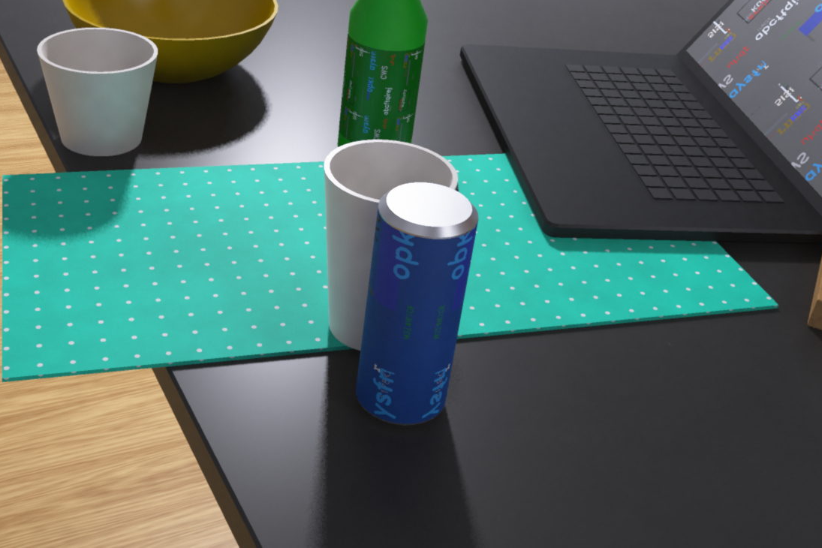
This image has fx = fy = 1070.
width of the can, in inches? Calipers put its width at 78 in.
78 in can't be right. It looks like about 2 in.

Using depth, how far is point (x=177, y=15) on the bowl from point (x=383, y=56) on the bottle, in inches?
about 12.4 in

